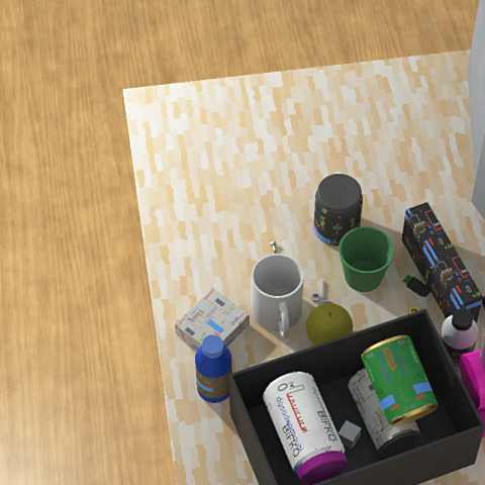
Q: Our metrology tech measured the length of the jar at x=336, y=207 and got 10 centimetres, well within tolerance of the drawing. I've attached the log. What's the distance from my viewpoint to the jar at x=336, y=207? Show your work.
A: Actual span ≈ 10.0 cm (given)
Edge pixels: (335, 244), (341, 174)
Span in pixels = √((341 - 335)² + (244 - 174)²) = 70 px
Focal length ≈ 1520 px
Depth = focal length × actual span / span in pixels = 1520 × 10.0 / 70 = 217.1 cm
